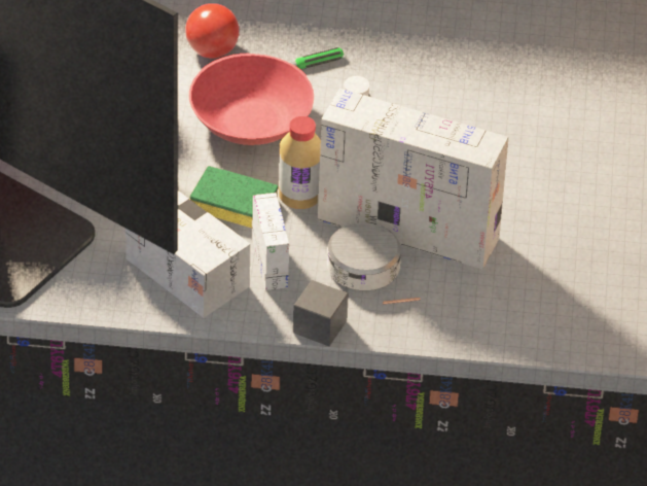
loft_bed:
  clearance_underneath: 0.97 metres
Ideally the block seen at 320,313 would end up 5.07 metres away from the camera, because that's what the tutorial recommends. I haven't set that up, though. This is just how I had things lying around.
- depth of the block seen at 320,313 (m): 3.87
